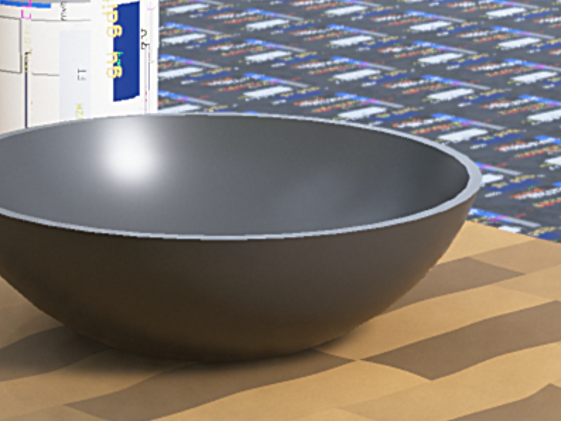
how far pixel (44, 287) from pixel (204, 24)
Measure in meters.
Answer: Estimated: 4.698 m.
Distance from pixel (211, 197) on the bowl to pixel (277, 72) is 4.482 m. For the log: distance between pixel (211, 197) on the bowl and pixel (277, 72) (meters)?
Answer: It's 4.482 m, as stated.
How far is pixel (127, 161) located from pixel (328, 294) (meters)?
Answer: It comes to 0.12 m.
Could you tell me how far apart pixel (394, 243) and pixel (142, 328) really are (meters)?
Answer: 0.063 m
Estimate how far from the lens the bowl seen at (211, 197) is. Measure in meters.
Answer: That's 0.8 m.
